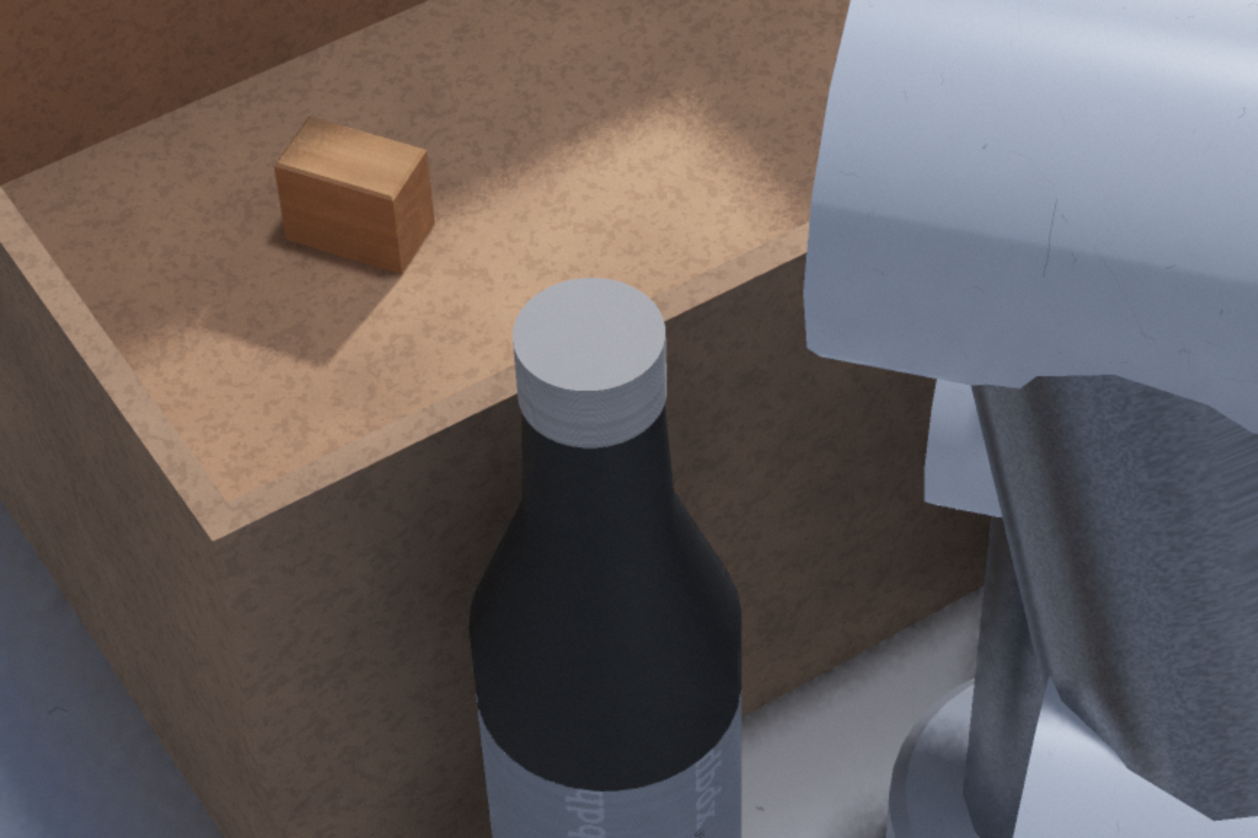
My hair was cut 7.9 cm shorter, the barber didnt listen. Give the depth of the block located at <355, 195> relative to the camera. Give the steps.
Real size ≈ 5.0 cm
Opposite edges: (274, 171), (433, 217)
Size in the image = √((433 - 274)² + (217 - 171)²) = 166 px
Focal length ≈ 3070 px
Distance from the camera = focal length · real size / size in the image = 3070 · 5.0 / 166 = 92.5 cm
